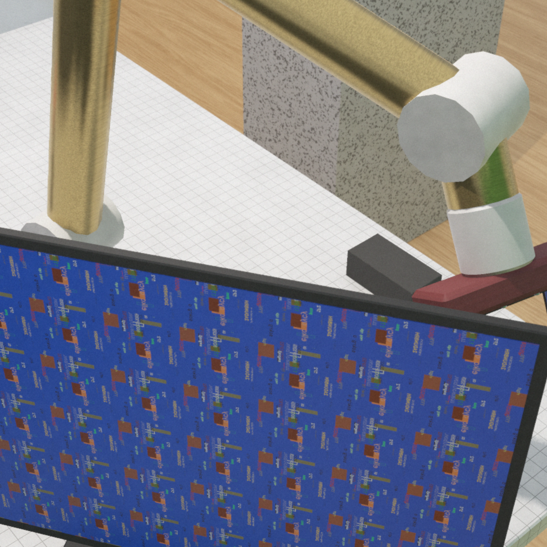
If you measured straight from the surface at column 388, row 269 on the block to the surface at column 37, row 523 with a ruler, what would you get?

20.7 inches

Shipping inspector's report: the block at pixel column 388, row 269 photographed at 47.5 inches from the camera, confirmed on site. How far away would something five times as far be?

237.5 inches

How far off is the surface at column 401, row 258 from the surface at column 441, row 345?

24 inches

